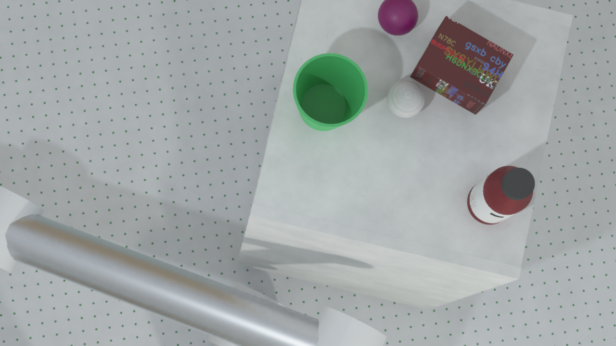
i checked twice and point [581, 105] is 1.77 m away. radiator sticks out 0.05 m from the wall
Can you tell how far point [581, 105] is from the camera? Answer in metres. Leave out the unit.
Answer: 1.77
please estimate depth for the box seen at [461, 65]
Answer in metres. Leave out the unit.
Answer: 1.2
